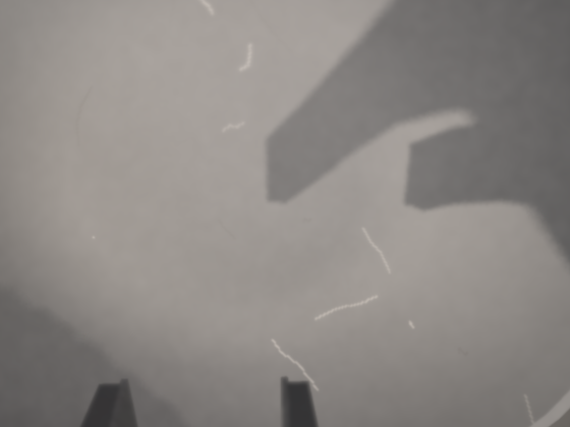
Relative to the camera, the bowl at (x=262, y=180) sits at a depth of 0.109 meters.
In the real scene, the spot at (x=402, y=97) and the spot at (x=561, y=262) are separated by 0.04 meters, point to point.
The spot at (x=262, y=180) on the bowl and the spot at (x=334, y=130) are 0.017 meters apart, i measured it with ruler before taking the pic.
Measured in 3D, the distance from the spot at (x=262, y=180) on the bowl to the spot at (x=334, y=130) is 0.017 meters.
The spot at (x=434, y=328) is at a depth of 0.116 meters.
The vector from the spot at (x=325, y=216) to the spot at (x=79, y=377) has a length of 0.065 meters.
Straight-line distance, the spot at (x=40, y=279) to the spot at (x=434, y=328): 0.083 meters.
